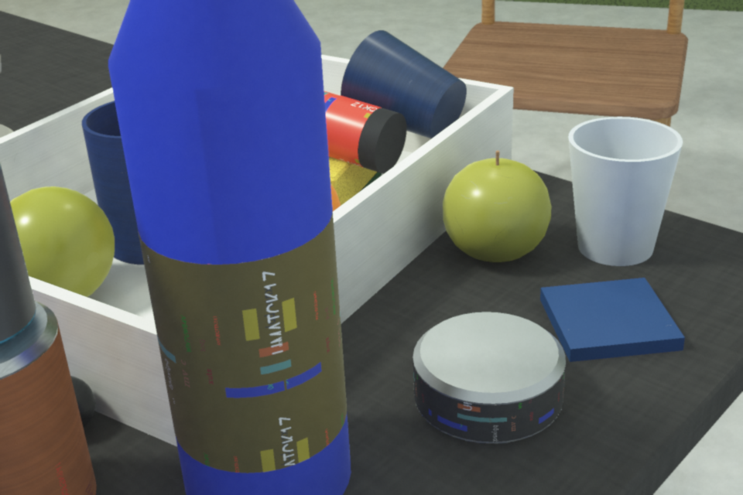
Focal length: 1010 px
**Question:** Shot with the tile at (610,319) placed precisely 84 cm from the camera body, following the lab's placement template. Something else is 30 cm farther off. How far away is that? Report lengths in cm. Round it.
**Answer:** 114

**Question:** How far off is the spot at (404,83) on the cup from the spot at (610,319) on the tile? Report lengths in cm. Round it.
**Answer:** 33

